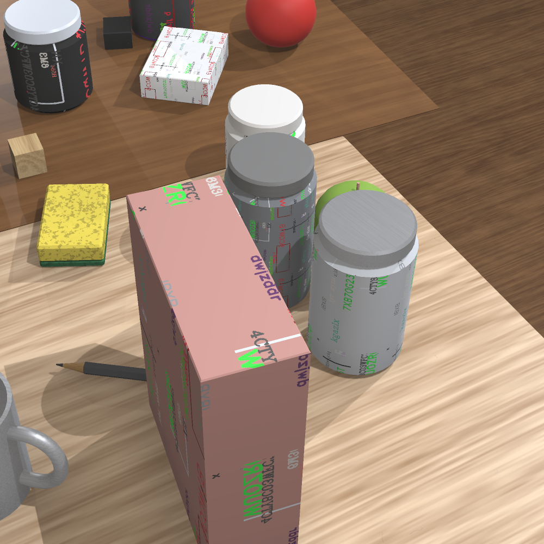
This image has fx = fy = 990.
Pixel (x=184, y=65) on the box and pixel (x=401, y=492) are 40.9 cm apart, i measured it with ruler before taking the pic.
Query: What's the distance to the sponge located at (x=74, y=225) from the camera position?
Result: 66.1 cm
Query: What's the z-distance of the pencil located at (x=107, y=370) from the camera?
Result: 58.8 cm
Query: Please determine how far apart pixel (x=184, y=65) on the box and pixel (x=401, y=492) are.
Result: 40.9 cm
